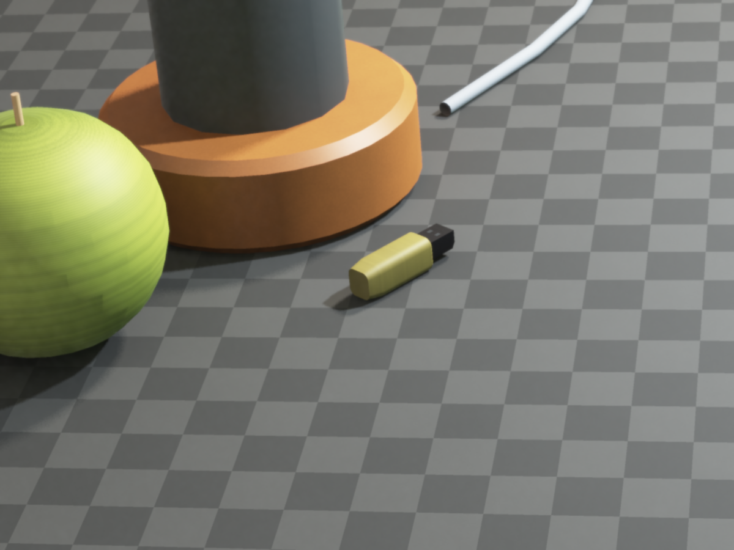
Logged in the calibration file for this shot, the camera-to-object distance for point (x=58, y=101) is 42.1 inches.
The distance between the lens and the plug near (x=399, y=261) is 35 inches.
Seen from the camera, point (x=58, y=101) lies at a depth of 42.1 inches.
